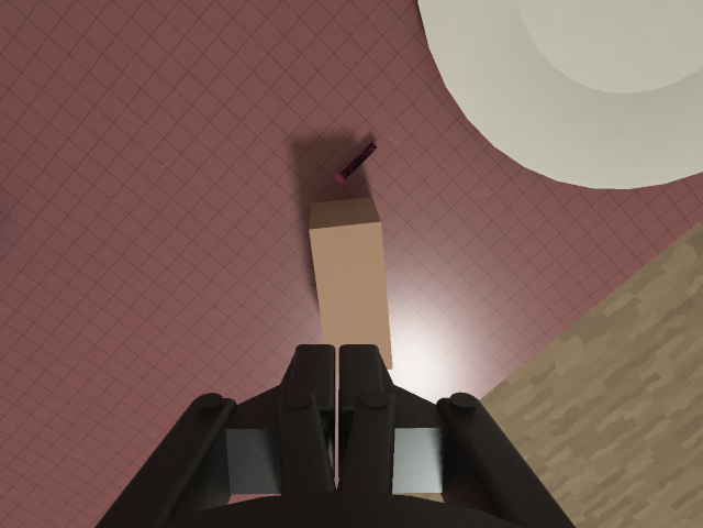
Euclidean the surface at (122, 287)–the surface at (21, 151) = 102 mm.
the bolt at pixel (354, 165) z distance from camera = 325 mm.
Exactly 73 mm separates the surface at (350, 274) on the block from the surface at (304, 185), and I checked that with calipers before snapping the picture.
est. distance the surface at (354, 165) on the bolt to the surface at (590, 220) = 165 mm.
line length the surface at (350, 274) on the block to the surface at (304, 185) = 73 mm.
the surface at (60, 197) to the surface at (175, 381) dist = 148 mm.
